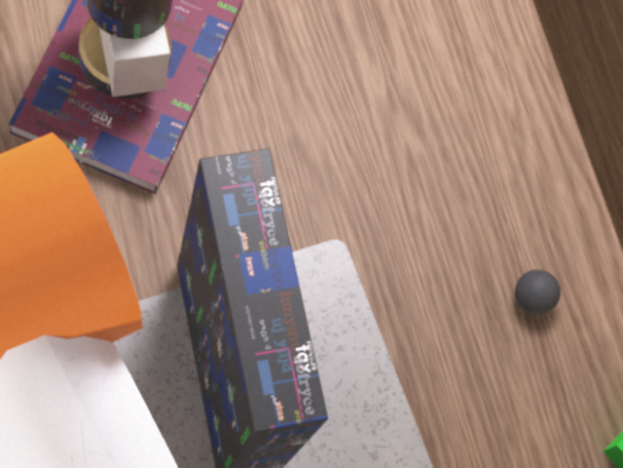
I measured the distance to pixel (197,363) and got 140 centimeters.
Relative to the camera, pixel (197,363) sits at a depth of 140 centimeters.
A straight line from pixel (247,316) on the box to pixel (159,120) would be 42 centimeters long.
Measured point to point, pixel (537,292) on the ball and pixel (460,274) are 9.1 centimeters apart.
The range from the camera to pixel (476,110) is 155.9 centimeters.
